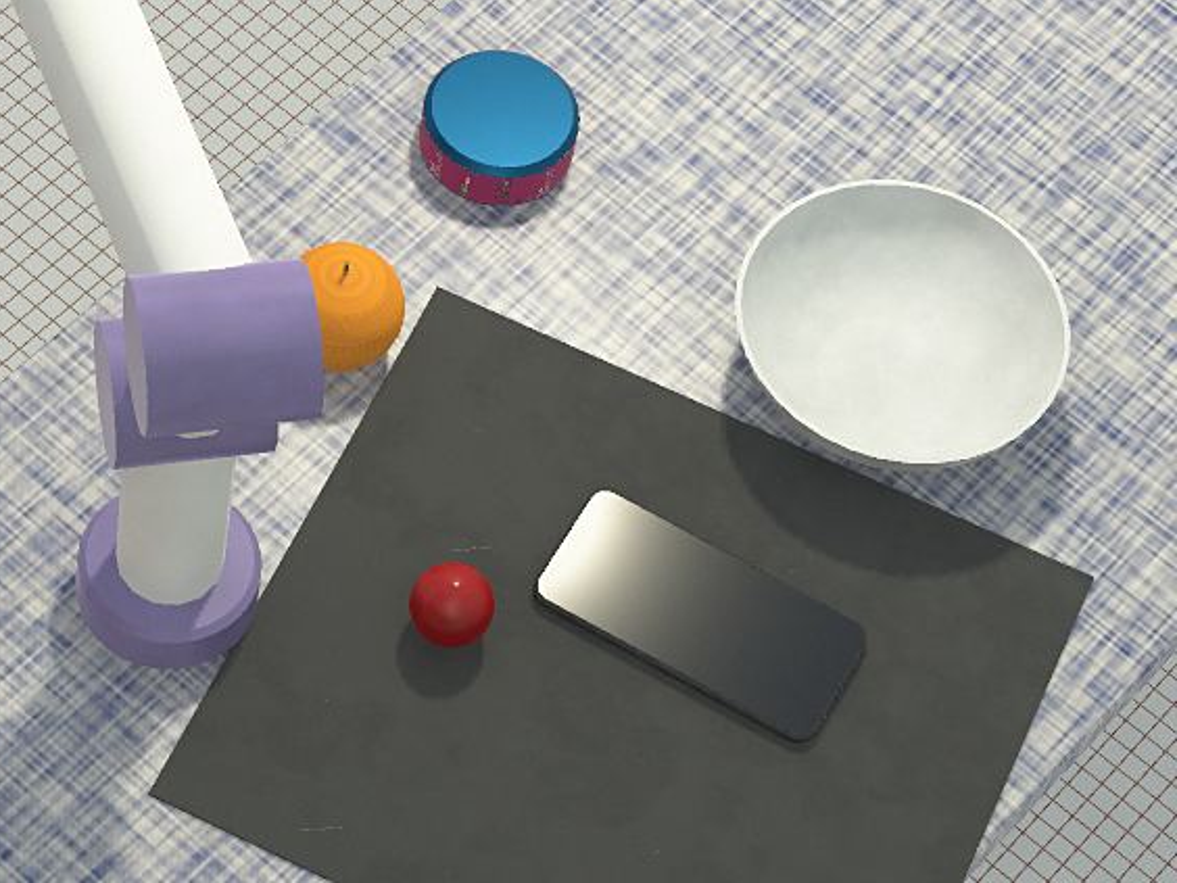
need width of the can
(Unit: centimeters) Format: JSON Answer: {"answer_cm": 8}
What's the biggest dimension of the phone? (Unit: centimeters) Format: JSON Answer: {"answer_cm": 16}
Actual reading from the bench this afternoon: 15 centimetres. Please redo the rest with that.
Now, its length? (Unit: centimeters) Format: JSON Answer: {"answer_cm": 15}
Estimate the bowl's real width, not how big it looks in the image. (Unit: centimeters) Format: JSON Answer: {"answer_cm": 16}
